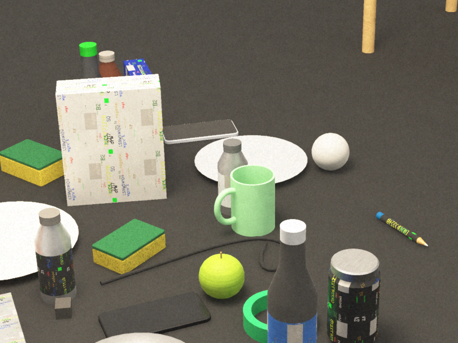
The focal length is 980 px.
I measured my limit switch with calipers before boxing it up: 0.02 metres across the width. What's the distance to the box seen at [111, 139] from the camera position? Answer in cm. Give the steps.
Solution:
Physical size ≈ 16.7 cm
Opposite edges: (61, 143), (162, 135)
Size in pixels = √((162 − 61)² + (143 − 135)²) = 101 px
Depth = focal length × physical size ÷ size in pixels = 980 × 16.7 ÷ 101 = 162.0 cm
